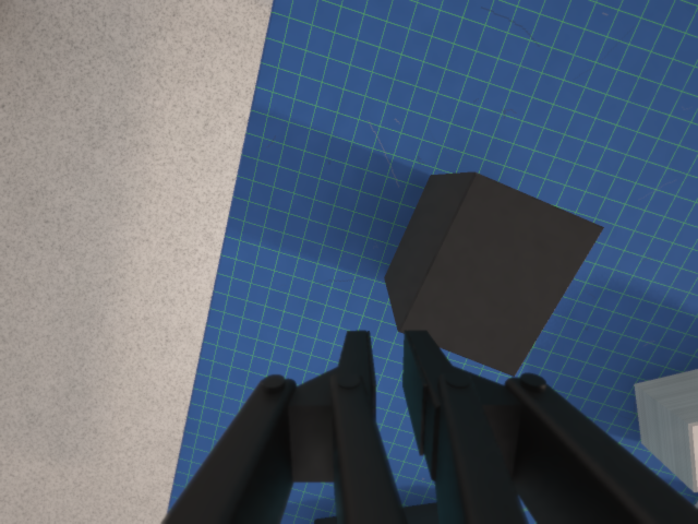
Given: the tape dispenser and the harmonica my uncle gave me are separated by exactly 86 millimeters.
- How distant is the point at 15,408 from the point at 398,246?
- 1760 millimeters
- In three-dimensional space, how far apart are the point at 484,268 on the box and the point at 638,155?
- 150 millimeters
